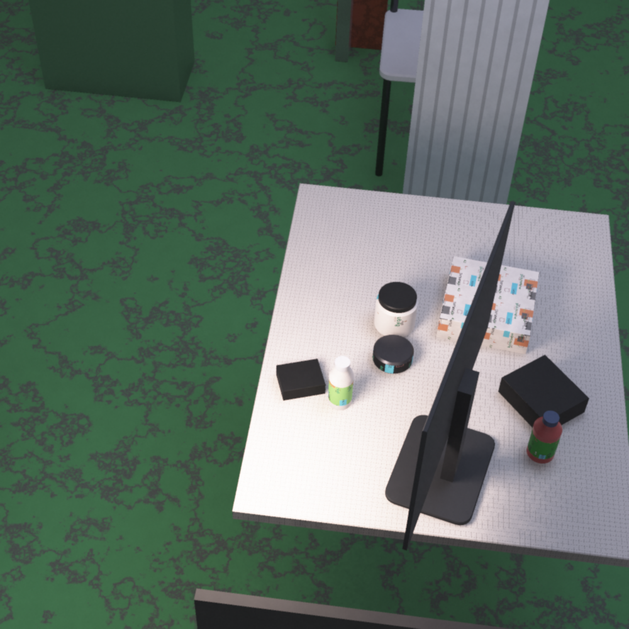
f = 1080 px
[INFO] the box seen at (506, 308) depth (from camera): 2.3m.
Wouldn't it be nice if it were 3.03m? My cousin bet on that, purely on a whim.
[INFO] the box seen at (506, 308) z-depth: 2.3m.
